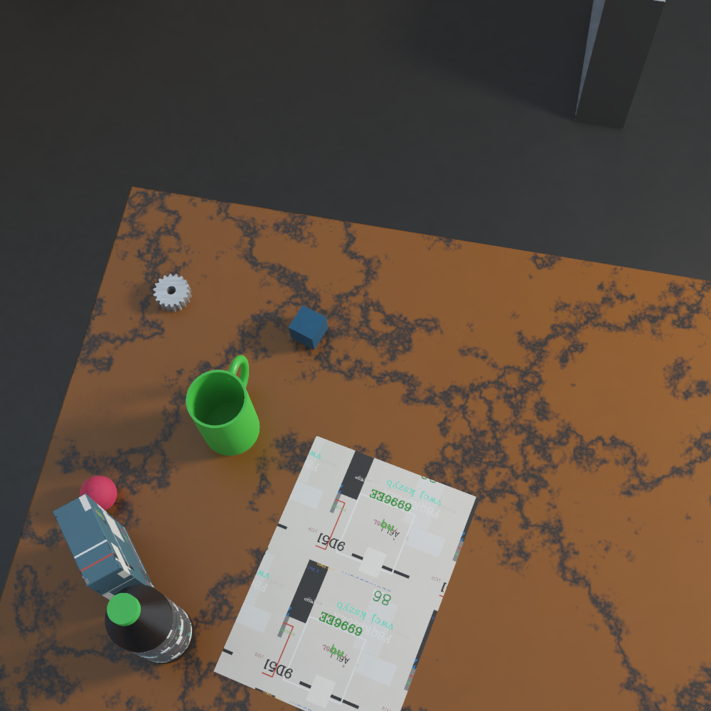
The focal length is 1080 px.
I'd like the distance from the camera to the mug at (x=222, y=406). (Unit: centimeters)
132.8 cm.
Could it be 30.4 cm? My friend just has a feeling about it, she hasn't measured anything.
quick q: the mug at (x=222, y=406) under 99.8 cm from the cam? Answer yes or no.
No.
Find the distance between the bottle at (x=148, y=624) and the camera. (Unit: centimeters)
107.8 cm.
